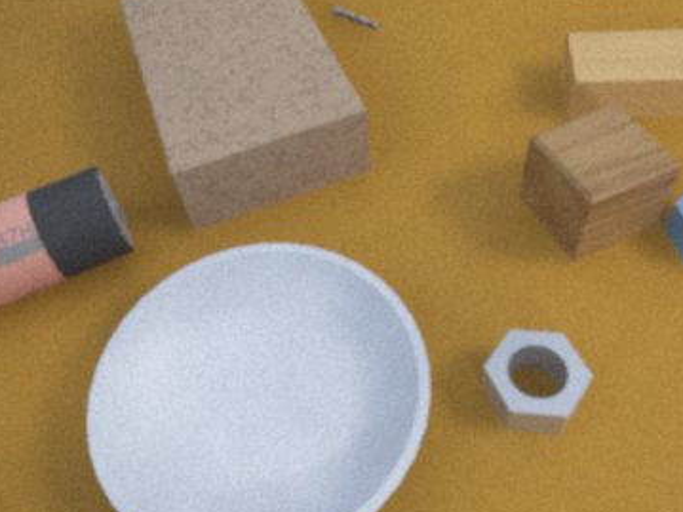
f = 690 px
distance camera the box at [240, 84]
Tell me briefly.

That's 252 mm.

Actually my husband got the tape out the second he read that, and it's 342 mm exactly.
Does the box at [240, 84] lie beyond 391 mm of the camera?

nope

